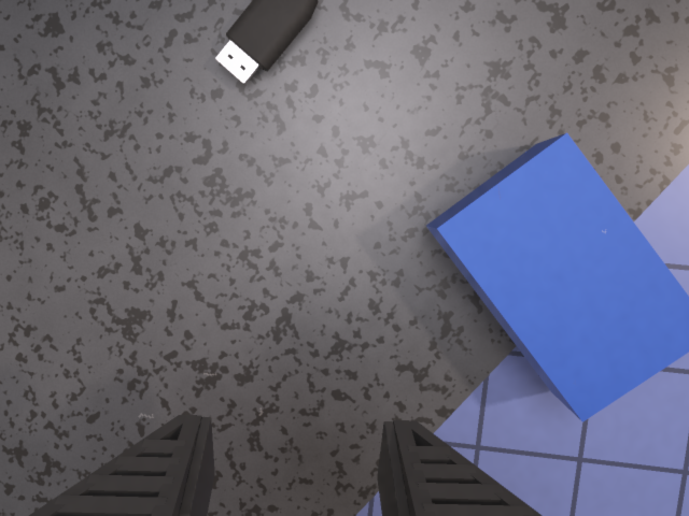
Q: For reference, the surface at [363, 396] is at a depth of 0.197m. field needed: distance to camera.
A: The depth is 0.197m.
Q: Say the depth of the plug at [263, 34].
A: Depth: 0.178m.
